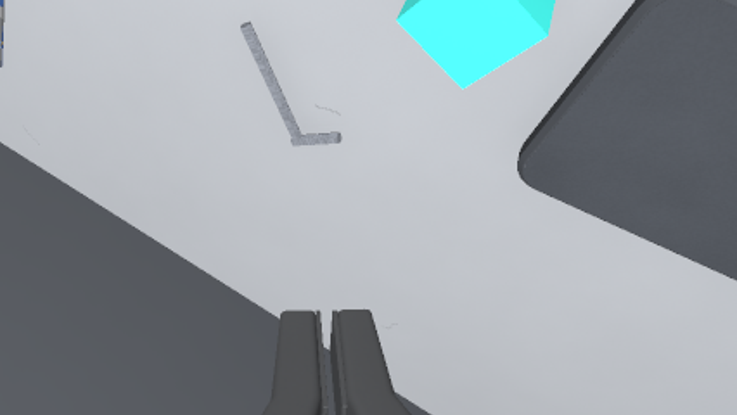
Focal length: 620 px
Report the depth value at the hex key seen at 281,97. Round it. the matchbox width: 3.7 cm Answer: 19 cm
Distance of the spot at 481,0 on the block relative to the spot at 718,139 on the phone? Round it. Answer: 7 cm
